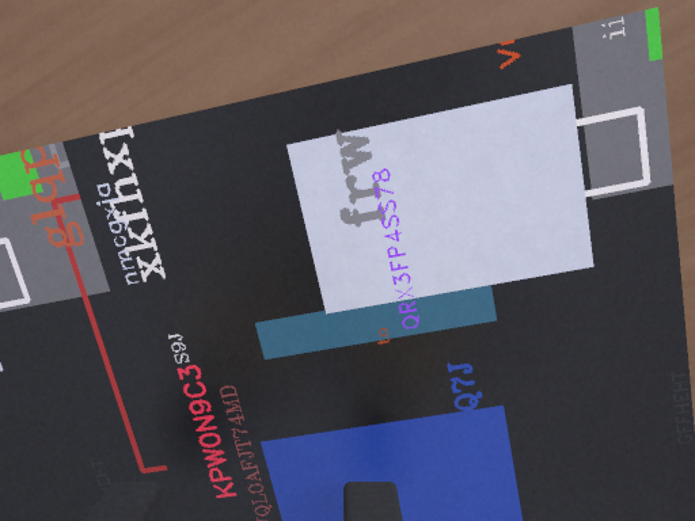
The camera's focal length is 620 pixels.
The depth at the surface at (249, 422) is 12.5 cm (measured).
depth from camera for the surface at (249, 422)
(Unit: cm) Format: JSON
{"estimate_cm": 12.5}

